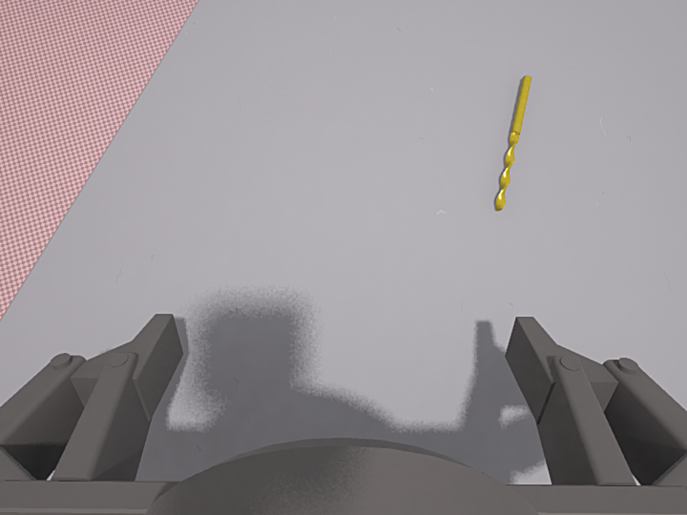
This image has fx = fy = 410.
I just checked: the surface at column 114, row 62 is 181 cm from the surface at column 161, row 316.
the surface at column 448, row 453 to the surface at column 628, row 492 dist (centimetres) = 9.6
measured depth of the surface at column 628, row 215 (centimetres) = 21.8
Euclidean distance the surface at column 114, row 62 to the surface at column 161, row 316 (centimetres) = 181
